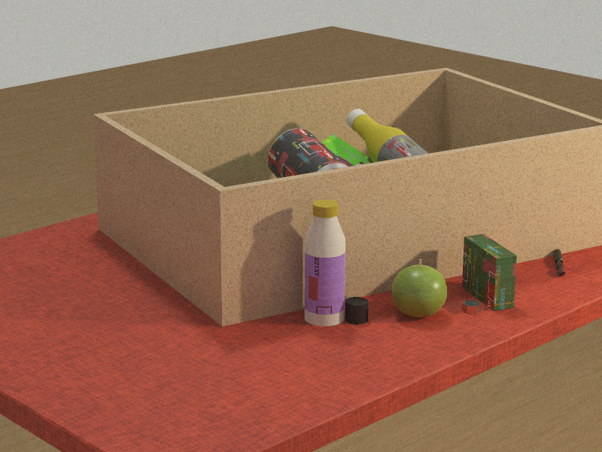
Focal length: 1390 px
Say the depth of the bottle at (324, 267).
5.4 ft
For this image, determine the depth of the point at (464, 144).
7.2 ft
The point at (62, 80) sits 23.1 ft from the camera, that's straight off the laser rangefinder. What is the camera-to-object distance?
23.1 ft
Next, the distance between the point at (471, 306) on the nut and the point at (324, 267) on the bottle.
0.7 ft
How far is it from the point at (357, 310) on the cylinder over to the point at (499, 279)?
0.6 ft
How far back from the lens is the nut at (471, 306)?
5.7 ft
